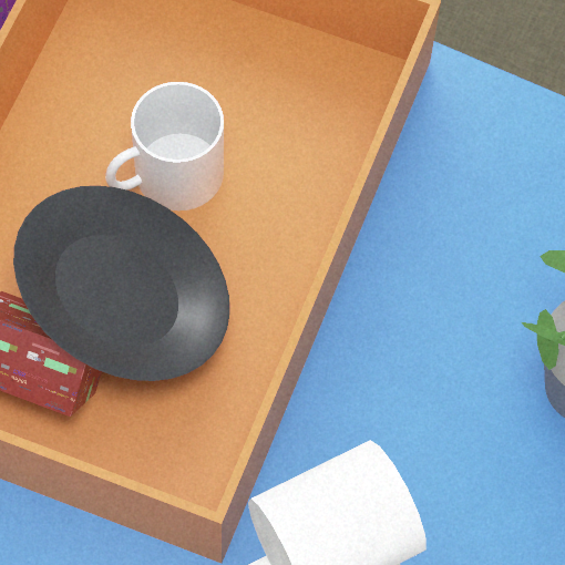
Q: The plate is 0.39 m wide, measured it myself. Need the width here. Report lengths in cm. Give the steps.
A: True size = 39.0 cm, as given
There's nothing to calculate: the width is 39.0 cm.
